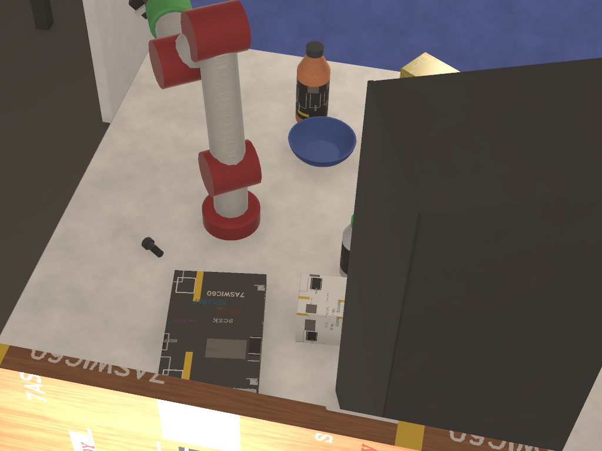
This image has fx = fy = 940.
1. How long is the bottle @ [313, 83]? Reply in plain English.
Along its longest axis, the bottle @ [313, 83] measures 0.4 feet.
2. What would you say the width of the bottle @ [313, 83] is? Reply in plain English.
Edge to edge, the bottle @ [313, 83] spans 0.2 feet.
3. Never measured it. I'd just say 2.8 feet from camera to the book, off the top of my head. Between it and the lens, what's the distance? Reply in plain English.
The camera is separated from the book by 4.4 feet.
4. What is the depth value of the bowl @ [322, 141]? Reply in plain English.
Seen from the camera, the bowl @ [322, 141] lies at a depth of 5.3 feet.
